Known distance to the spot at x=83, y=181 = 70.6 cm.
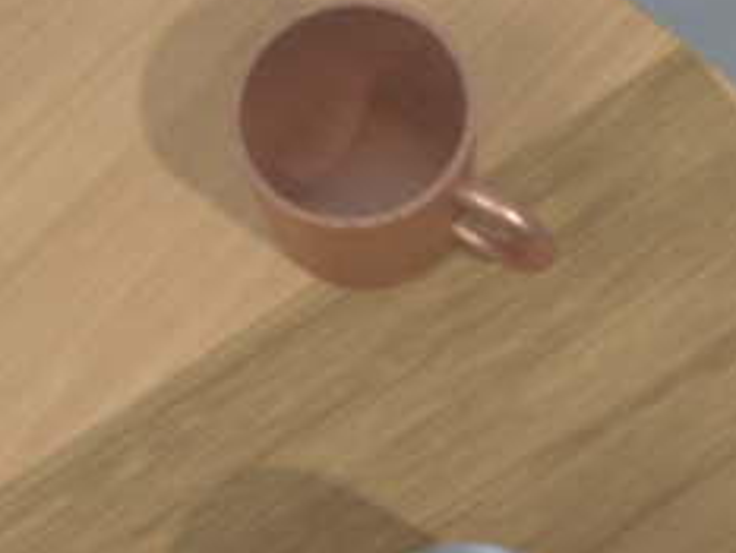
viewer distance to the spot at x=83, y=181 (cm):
70.6
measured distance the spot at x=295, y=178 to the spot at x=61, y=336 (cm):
14.1
